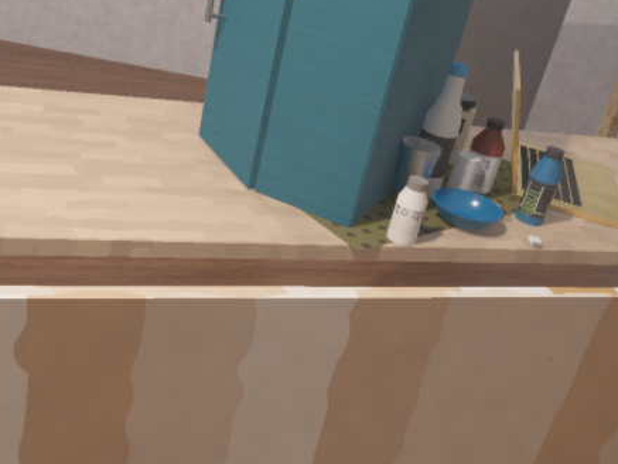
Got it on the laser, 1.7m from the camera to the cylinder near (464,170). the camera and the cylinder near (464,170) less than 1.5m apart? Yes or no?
No
